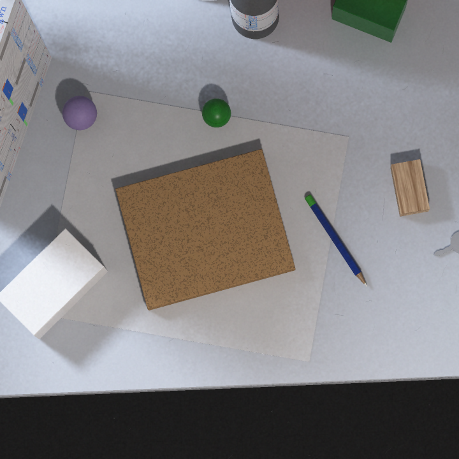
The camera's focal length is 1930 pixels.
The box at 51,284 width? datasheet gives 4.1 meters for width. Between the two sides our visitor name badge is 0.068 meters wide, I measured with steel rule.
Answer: About 0.07 meters, going by the photo. Is 4.1 meters a typo?
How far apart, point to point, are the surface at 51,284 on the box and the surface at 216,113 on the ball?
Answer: 0.29 meters
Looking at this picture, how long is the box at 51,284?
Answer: 0.12 meters
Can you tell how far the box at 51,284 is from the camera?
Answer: 2.33 meters
